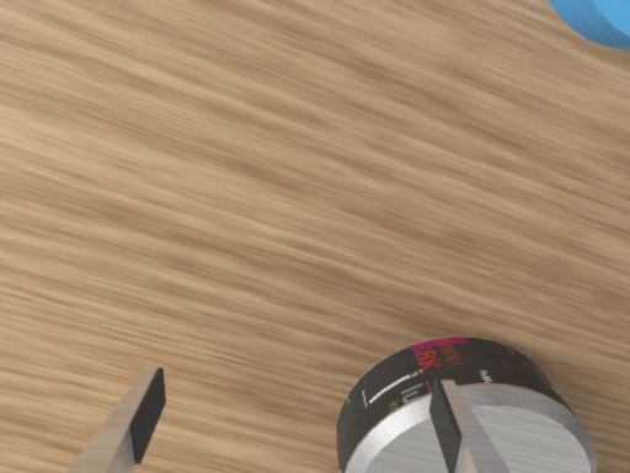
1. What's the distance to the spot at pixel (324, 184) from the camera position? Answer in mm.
150
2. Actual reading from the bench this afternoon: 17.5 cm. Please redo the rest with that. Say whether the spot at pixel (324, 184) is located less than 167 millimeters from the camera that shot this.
no
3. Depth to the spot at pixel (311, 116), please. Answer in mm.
166
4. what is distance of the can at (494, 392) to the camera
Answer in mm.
165
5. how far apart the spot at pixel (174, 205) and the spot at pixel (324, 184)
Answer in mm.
56
